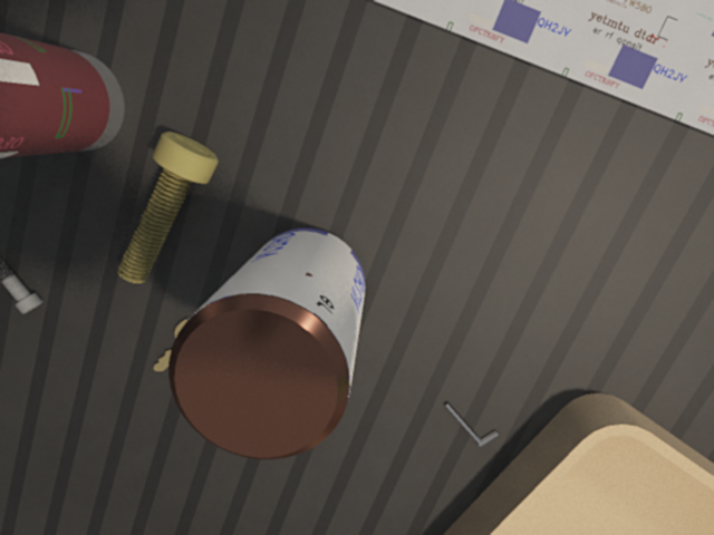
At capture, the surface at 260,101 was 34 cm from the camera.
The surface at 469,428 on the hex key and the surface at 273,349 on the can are 23.2 cm apart.
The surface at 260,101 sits 34 cm from the camera.
